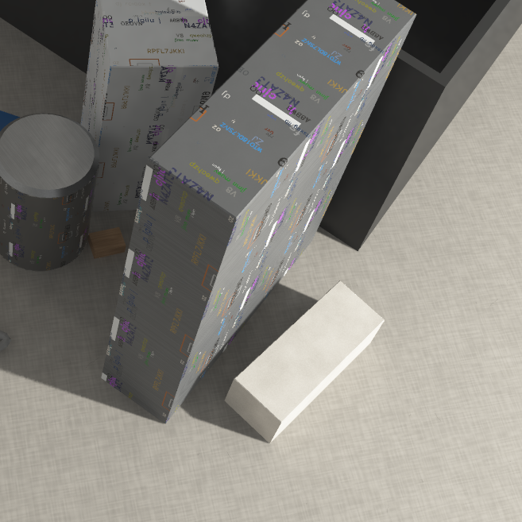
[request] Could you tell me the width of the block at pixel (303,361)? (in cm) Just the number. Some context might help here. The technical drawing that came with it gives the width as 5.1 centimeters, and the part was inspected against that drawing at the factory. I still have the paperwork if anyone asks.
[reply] 5.1
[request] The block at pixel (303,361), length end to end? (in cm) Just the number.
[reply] 13
